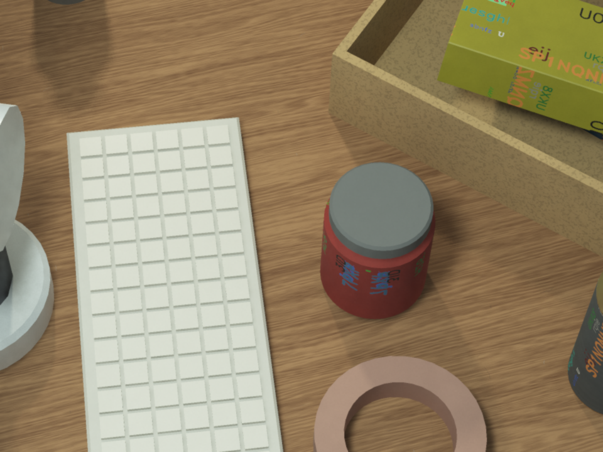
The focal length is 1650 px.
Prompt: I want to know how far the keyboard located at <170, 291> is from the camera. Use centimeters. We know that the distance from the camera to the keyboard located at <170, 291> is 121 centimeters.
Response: 121

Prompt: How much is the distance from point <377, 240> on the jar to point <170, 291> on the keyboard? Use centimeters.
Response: 17

